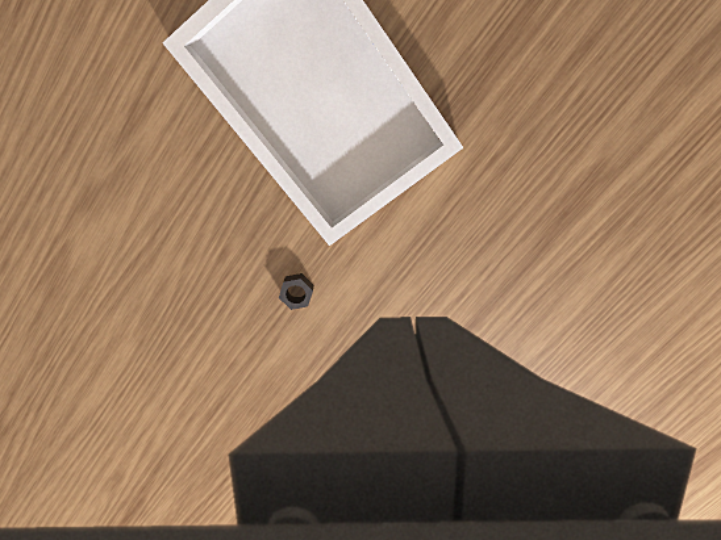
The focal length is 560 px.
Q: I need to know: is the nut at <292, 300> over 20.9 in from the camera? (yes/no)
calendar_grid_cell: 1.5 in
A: no
